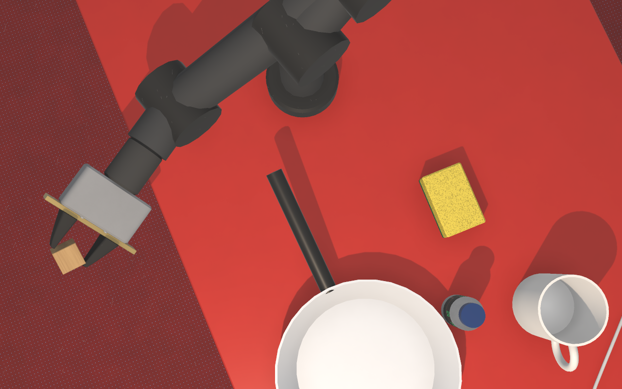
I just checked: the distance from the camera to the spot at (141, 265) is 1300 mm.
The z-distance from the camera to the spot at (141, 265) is 1300 mm.
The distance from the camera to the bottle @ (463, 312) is 655 mm.
